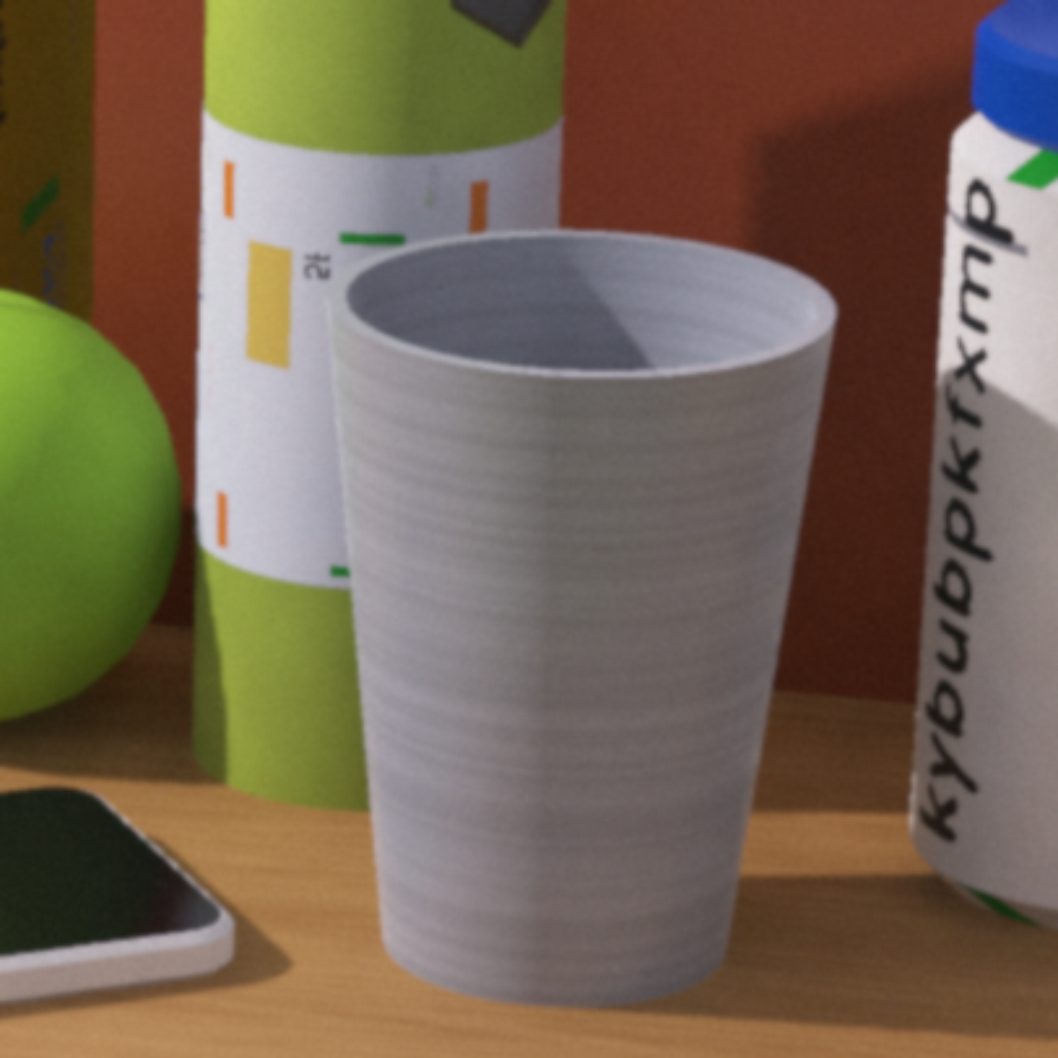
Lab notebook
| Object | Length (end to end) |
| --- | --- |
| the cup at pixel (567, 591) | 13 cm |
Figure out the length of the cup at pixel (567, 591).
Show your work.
Actual span = 13.0 cm (from the question)
Answer: 13.0 cm
